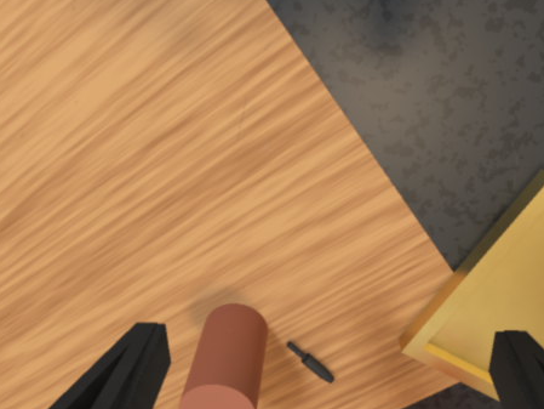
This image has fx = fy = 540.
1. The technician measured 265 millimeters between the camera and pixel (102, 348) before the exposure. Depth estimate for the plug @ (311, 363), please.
About 251 millimeters
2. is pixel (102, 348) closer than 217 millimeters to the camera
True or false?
False
